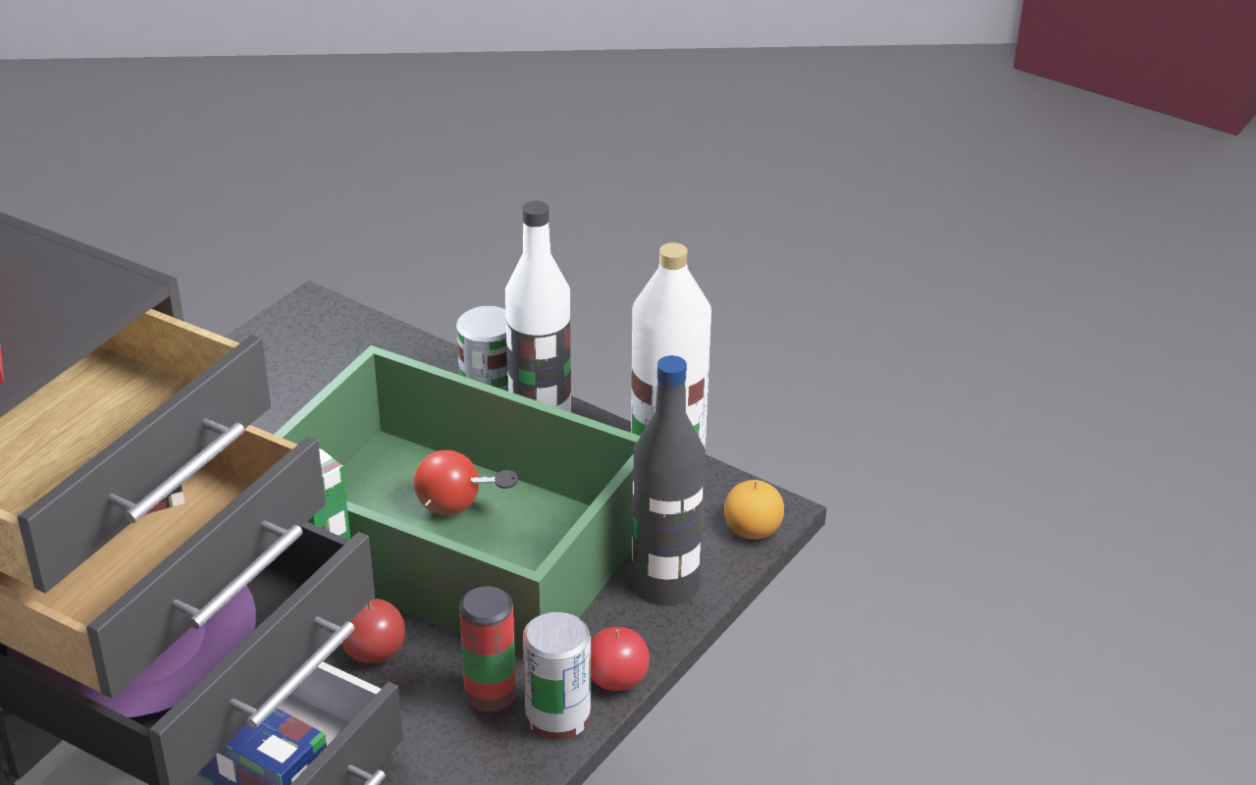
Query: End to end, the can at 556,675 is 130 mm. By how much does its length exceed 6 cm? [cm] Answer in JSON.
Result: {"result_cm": 7}
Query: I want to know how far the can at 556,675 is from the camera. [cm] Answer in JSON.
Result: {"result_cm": 182}
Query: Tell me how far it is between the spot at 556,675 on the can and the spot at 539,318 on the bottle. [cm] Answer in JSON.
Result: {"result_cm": 50}
